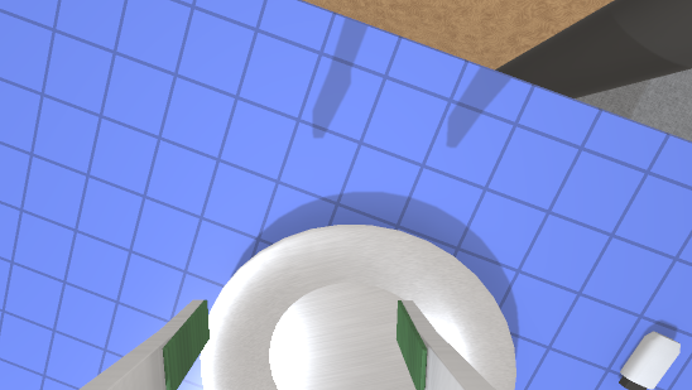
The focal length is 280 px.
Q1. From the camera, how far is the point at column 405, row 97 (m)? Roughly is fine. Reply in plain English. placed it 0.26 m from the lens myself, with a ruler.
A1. Based on your figure, 0.26 m.

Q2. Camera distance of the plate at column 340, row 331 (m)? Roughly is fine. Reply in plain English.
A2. It's 0.28 m away.

